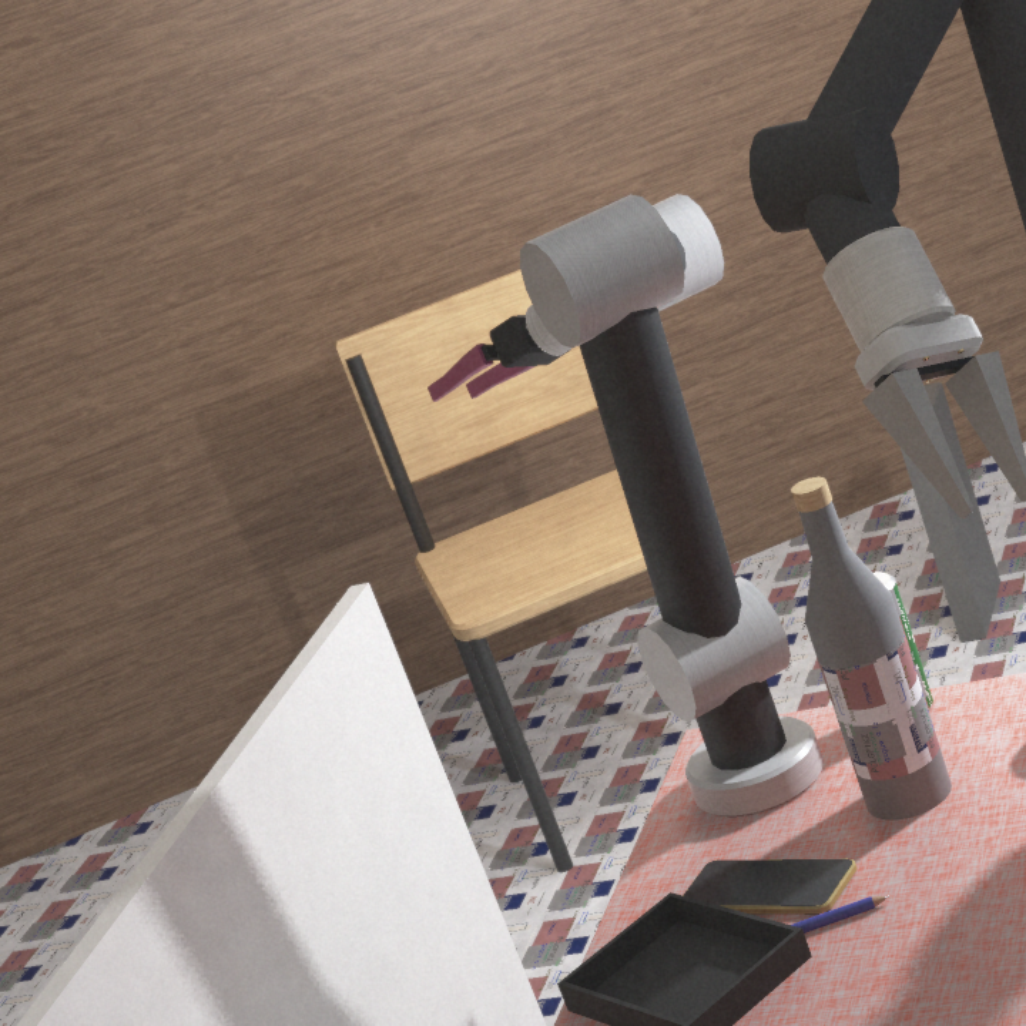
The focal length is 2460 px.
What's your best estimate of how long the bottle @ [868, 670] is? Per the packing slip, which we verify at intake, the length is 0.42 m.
0.42 m.

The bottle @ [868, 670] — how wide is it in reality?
0.1 m.

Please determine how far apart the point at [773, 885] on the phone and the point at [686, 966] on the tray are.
0.15 m.

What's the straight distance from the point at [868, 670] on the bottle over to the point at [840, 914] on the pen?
0.28 m.

